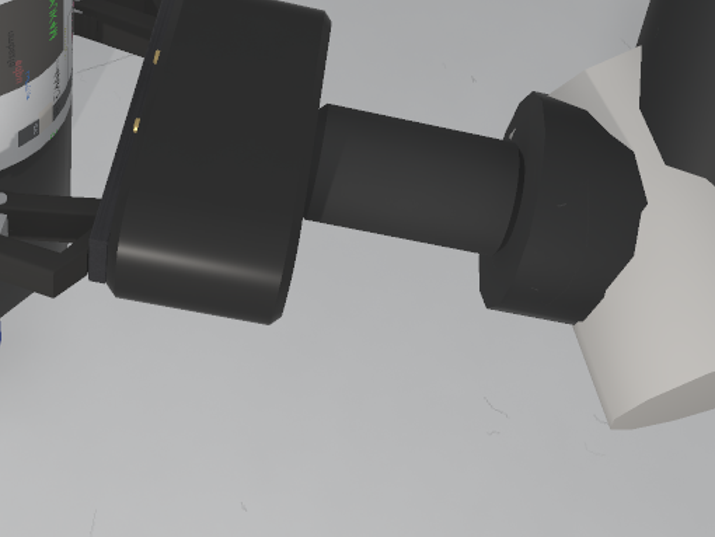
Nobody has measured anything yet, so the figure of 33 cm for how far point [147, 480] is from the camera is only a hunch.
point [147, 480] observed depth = 51.3 cm
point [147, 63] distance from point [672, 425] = 29.6 cm
